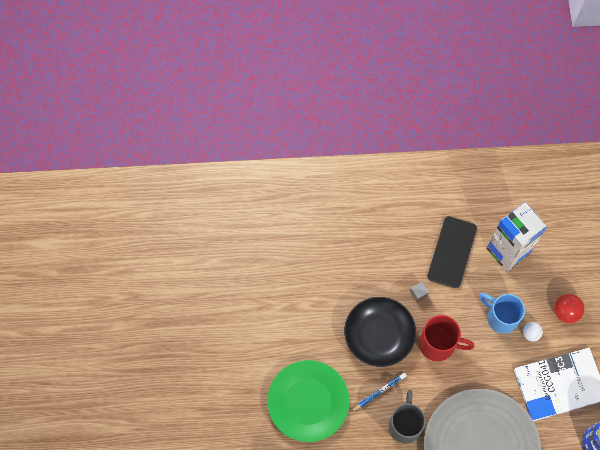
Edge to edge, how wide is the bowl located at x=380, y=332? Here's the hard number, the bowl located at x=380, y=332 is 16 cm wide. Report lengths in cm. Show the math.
Physical size = 16.0 cm, as given
Answer: 16.0 cm
